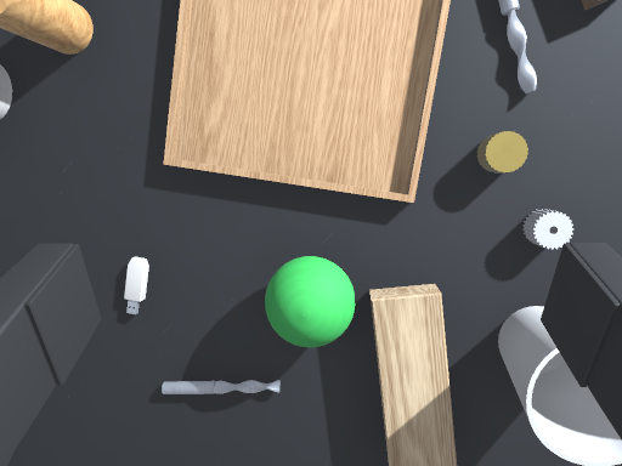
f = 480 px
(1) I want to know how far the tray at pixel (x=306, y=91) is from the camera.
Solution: 36.6 cm
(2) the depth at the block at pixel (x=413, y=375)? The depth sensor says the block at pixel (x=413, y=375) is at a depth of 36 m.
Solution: Roughly 35.6 cm. The 36 m figure must have the wrong number or unit.
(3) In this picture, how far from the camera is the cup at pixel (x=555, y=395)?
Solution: 34.6 cm
